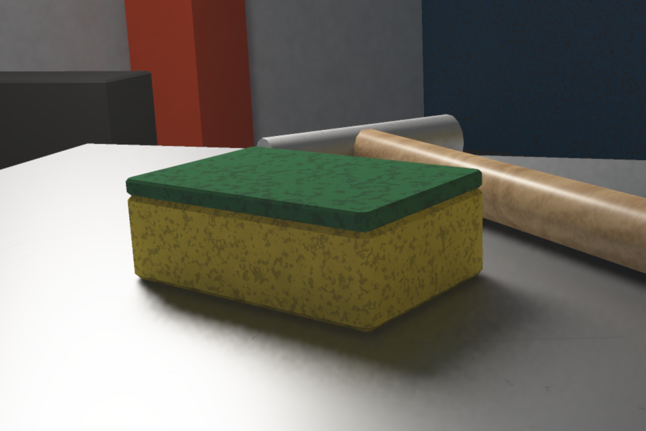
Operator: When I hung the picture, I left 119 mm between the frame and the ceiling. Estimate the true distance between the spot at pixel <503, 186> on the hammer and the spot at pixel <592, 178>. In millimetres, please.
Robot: approximately 114 mm
